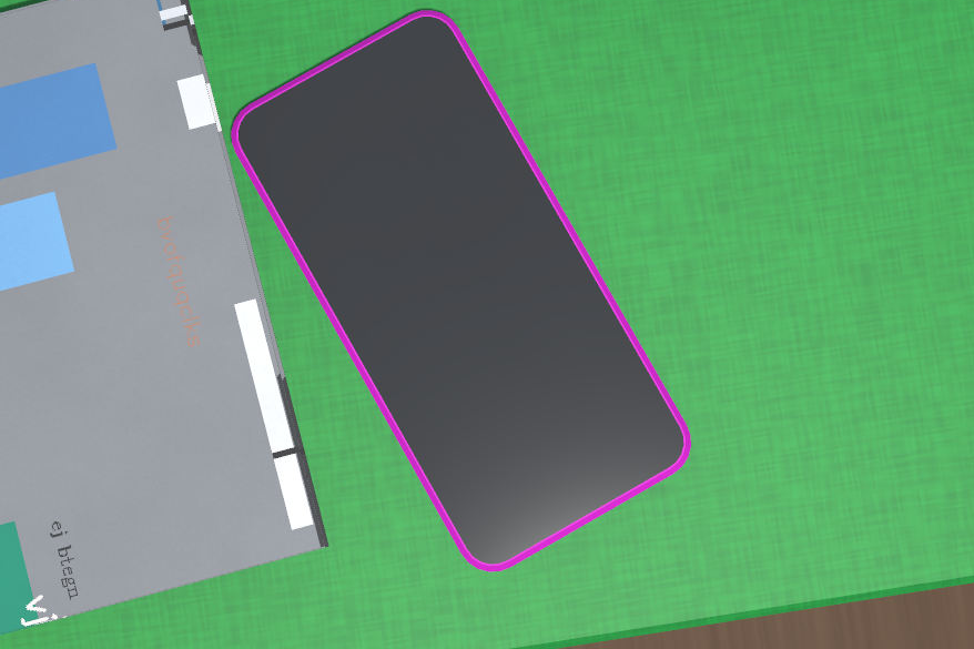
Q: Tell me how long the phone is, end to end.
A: 5.6 inches
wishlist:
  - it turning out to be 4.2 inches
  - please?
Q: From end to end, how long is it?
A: 5.6 inches
